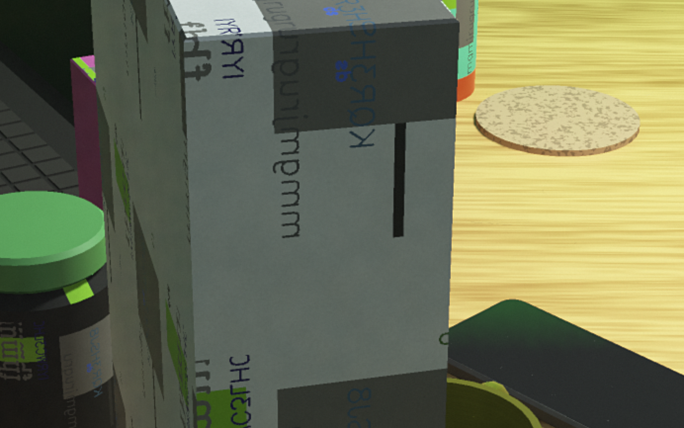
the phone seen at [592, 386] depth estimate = 0.815m.
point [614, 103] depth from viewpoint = 1.118m.
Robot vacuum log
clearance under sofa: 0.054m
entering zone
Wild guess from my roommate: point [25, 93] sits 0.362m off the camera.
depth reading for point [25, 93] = 1.103m.
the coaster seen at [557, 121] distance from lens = 1.093m.
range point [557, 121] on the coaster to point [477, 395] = 0.447m.
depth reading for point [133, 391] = 0.573m.
